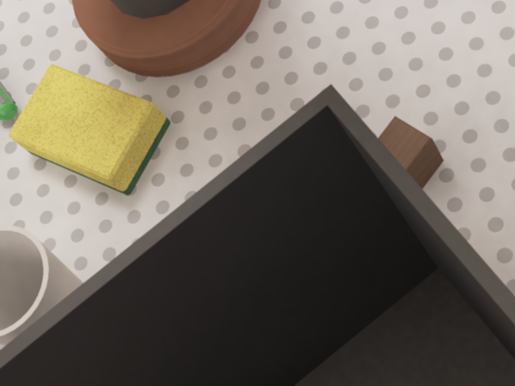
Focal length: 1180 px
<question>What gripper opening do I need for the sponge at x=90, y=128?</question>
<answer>59 mm</answer>
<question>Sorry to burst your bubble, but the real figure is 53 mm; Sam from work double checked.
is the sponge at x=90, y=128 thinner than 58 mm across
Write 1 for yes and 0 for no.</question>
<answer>1</answer>
